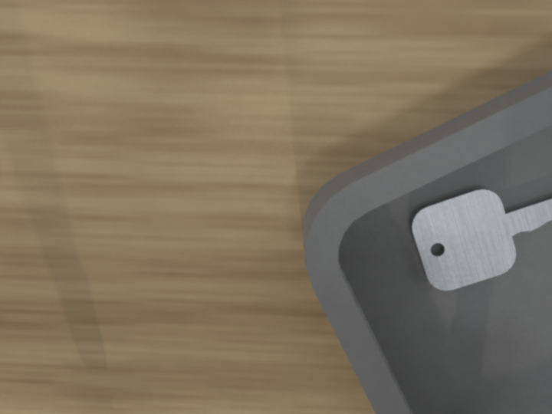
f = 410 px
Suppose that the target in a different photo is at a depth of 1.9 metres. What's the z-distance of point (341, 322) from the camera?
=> 0.098 metres
